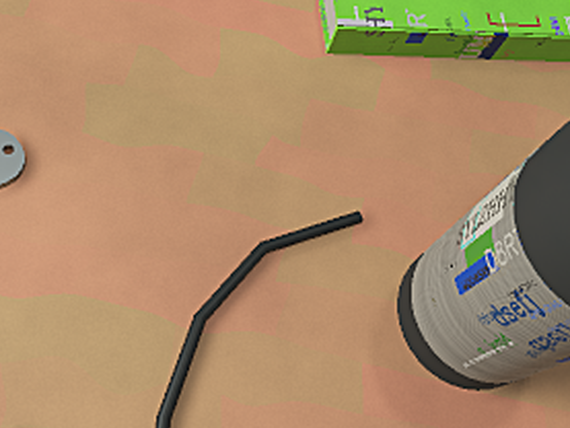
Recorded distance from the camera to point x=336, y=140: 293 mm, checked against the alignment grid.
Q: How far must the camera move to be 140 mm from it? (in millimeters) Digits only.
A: 153
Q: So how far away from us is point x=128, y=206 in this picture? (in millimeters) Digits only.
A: 264
